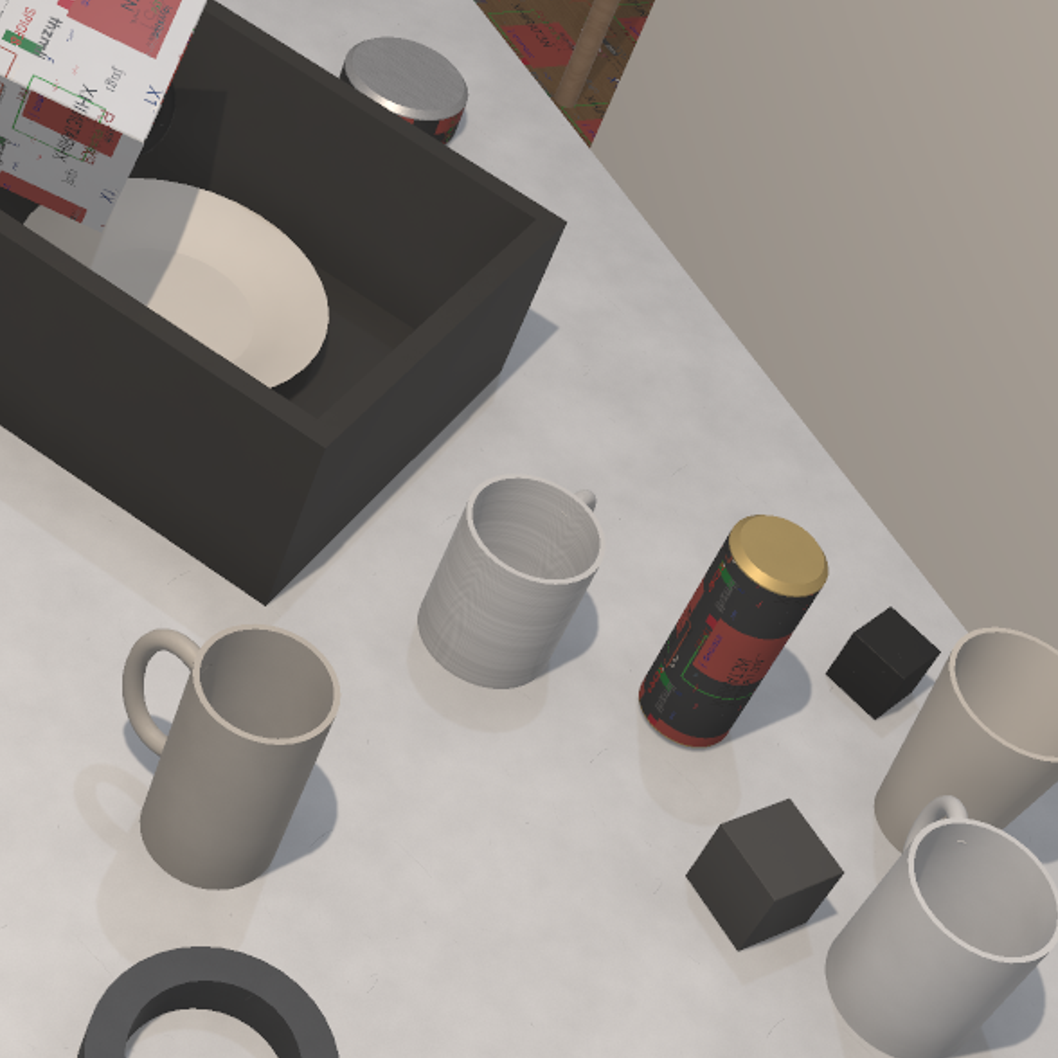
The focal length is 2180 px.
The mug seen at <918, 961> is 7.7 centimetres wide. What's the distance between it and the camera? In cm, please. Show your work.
True size ≈ 7.7 cm (from the question)
Edges: (873, 893), (1013, 991)
Size in pixels = √((1013 - 873)² + (991 - 893)²) = 171 px
Distance = focal length × true size / size in pixels = 2180 × 7.7 / 171 = 98.2 cm
